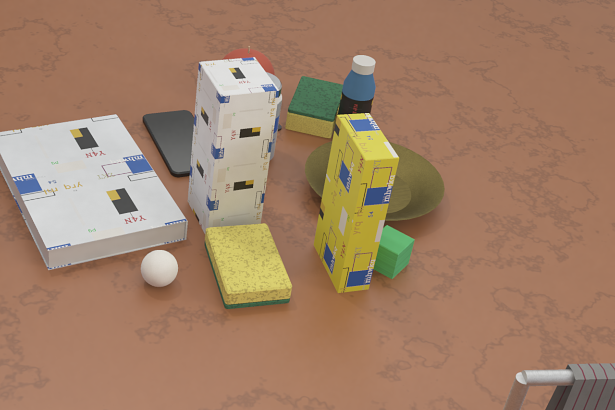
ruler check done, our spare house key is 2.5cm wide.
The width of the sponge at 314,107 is 7cm.
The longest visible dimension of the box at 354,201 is 20cm.
